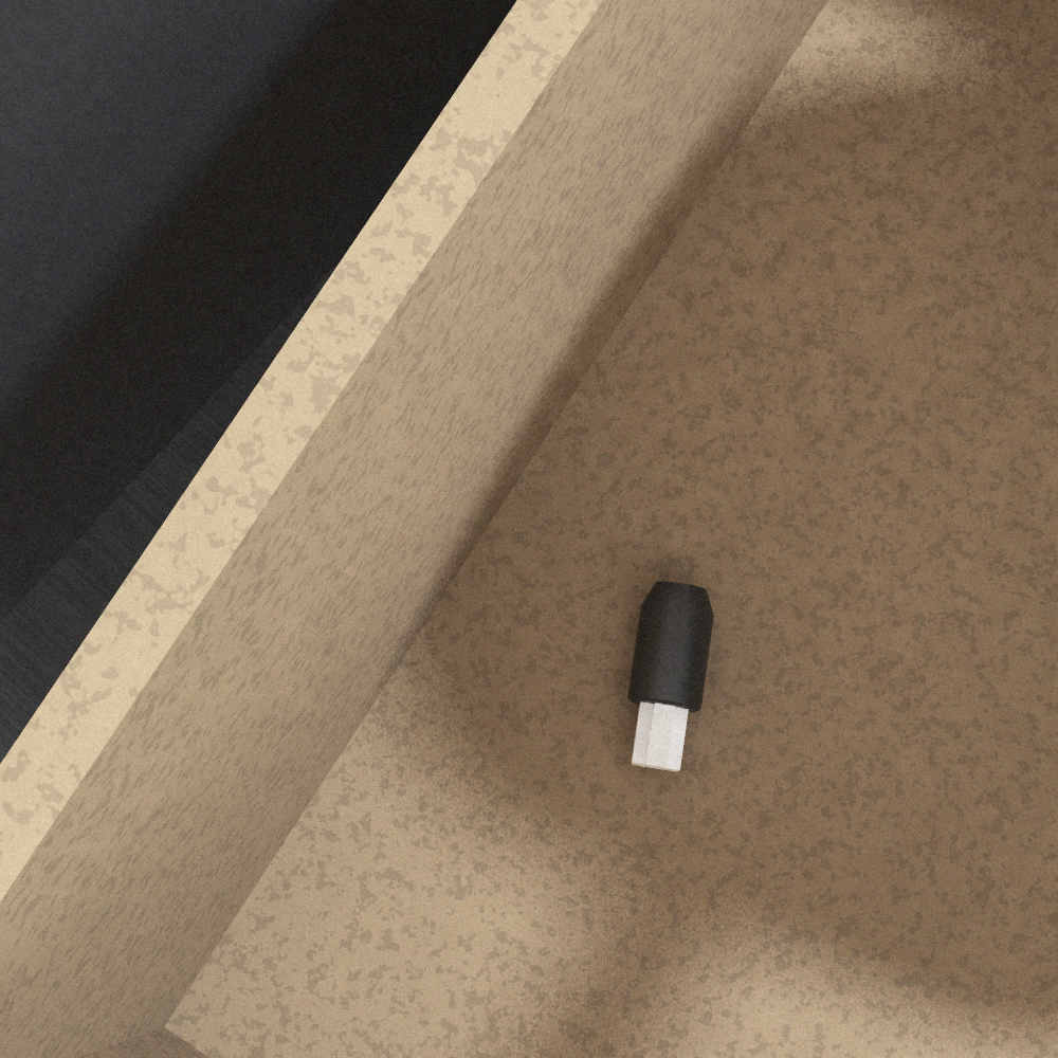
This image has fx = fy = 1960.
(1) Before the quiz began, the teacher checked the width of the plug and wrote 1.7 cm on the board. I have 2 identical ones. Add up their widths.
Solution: 3.4 cm
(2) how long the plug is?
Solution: Around 4.4 cm
